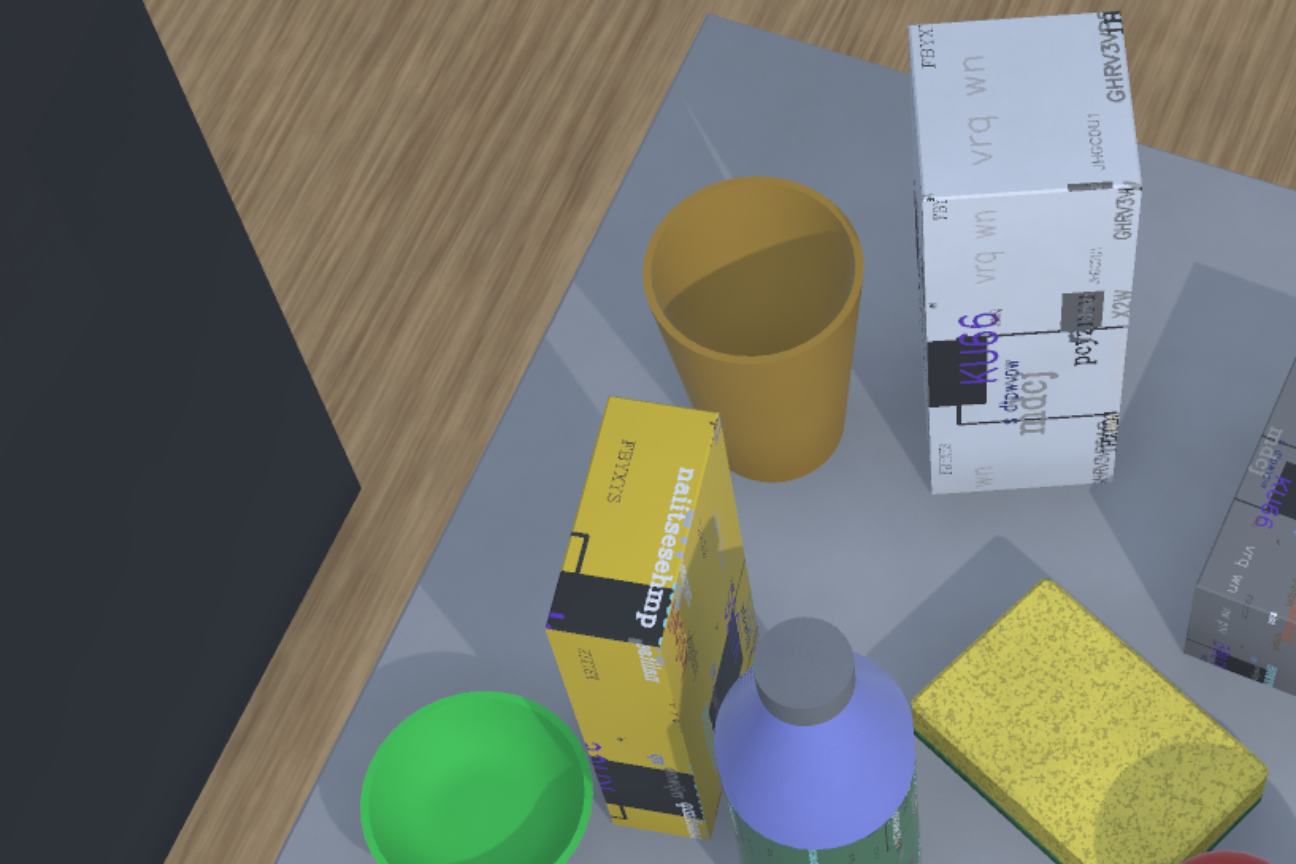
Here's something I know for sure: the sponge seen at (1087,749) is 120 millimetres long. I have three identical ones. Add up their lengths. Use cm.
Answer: 36 cm
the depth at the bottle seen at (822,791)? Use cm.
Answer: 86.3 cm
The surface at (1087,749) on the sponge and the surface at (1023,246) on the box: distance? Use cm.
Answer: 19.8 cm
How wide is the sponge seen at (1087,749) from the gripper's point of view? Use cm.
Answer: 8.1 cm
